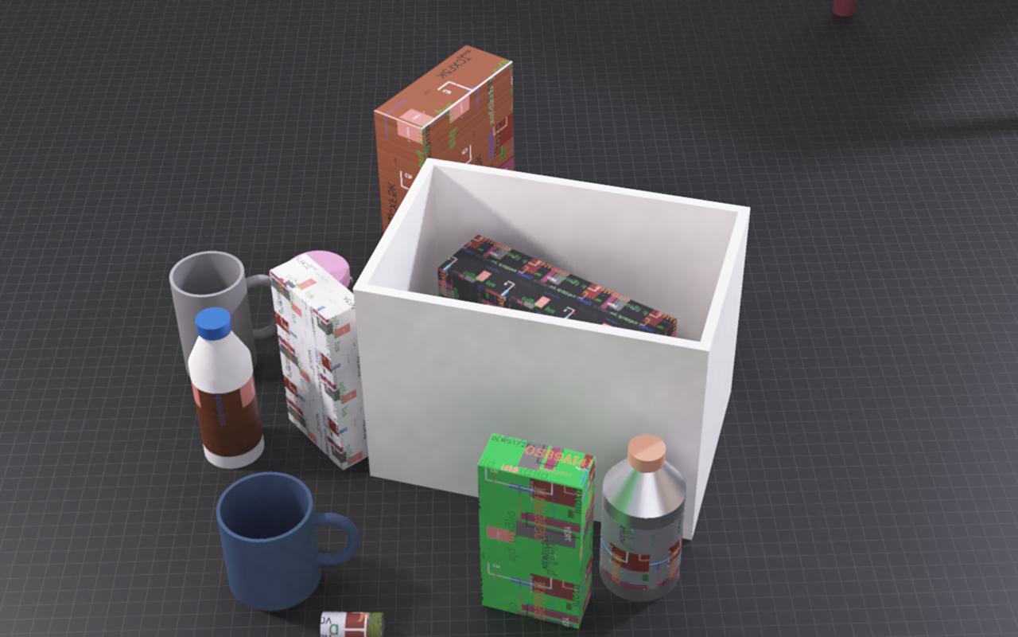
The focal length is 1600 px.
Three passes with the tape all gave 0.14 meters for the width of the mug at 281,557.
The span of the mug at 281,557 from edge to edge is 0.14 meters.
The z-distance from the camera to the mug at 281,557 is 1.65 meters.
